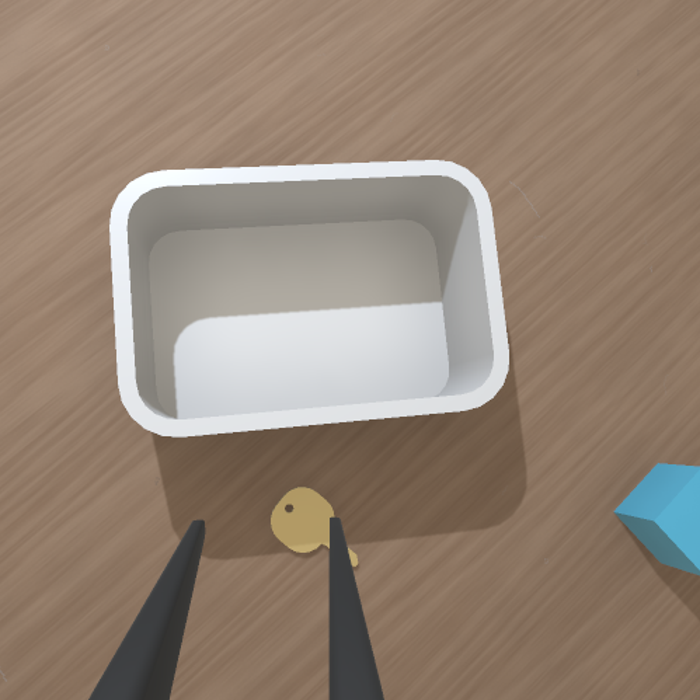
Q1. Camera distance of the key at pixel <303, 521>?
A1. ~31.9 cm

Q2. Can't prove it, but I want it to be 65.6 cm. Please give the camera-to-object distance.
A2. ~31.9 cm

